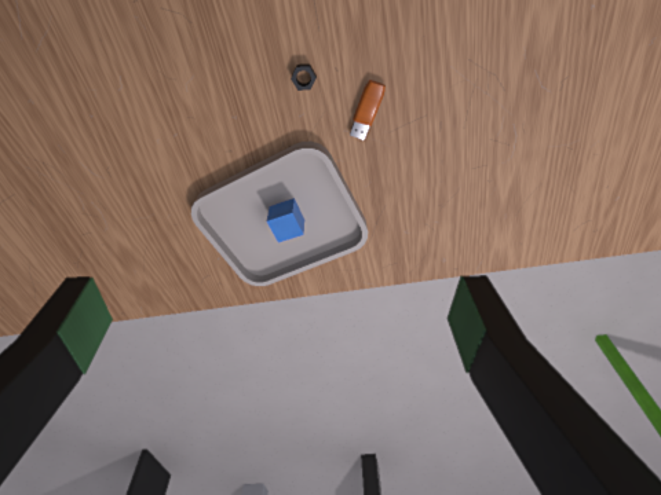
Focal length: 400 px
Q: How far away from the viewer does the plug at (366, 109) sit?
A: 30.1 cm
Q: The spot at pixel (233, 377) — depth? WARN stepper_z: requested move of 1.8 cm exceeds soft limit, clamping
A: 204.7 cm
